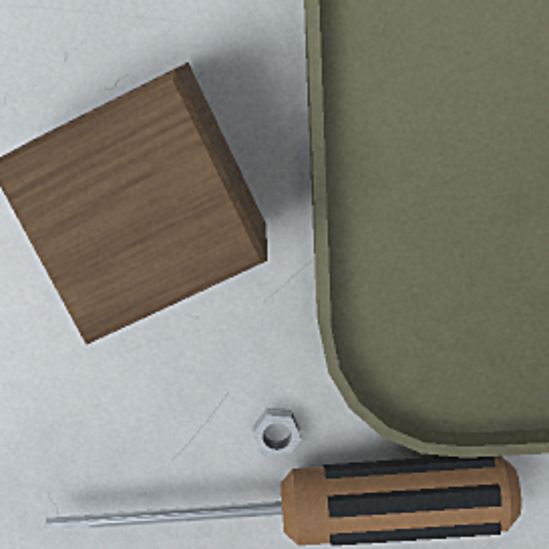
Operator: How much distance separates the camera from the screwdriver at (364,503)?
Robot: 229 millimetres
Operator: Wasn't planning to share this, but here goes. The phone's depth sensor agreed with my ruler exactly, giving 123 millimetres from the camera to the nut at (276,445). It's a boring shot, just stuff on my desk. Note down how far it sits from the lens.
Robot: 123 millimetres
